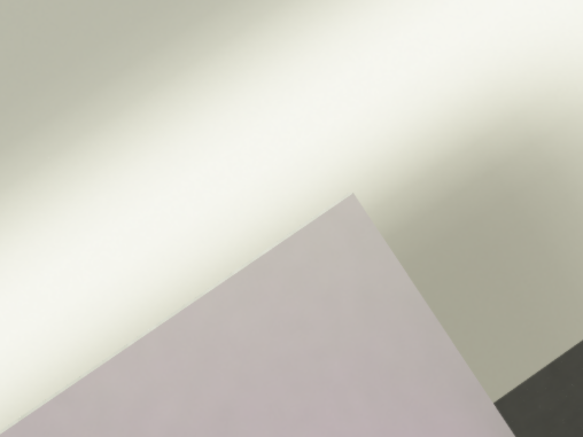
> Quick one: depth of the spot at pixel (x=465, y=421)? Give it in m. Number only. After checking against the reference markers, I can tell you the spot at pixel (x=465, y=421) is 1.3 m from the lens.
1.3
